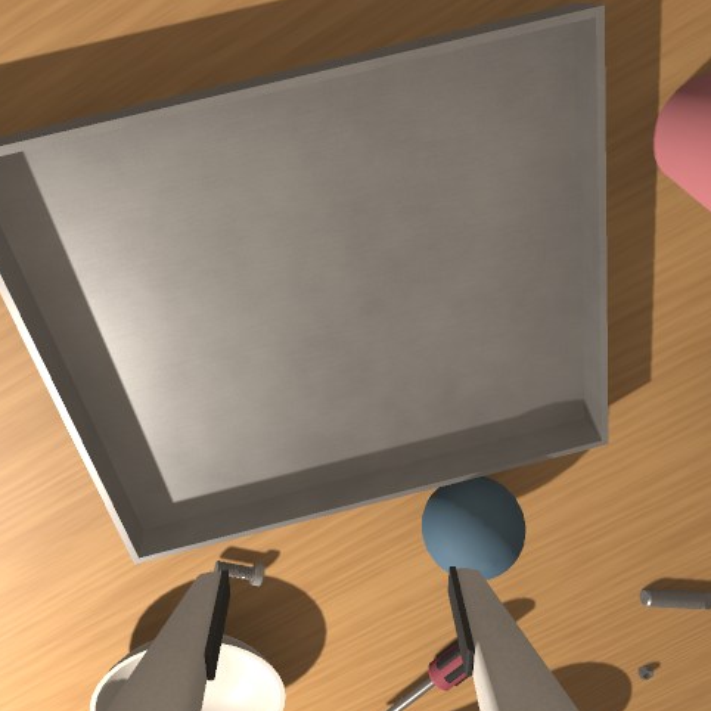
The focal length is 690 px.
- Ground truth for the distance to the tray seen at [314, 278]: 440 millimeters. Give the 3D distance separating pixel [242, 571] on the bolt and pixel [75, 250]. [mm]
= 280
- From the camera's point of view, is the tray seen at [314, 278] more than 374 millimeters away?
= yes
